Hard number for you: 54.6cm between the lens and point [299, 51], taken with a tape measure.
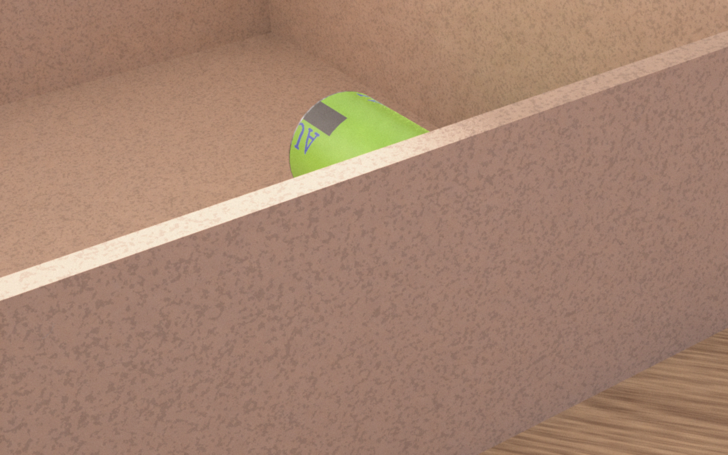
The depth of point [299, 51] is 54.6cm.
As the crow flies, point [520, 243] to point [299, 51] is 29.4cm.
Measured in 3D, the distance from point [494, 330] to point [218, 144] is 21.1cm.
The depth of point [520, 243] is 27.5cm.
